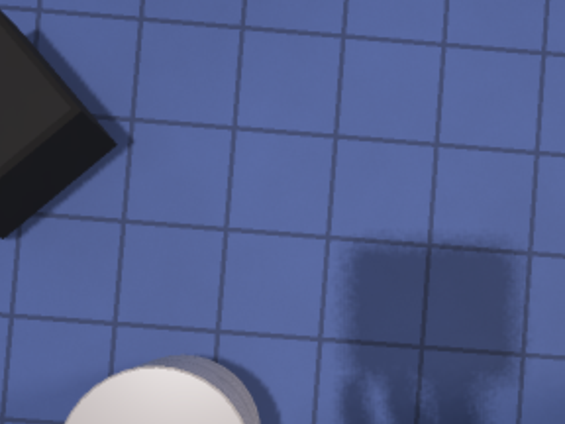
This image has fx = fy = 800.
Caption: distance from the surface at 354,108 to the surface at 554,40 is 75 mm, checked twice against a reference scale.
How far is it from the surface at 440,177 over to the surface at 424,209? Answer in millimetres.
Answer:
12 mm
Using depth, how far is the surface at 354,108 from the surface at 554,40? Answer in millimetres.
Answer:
75 mm
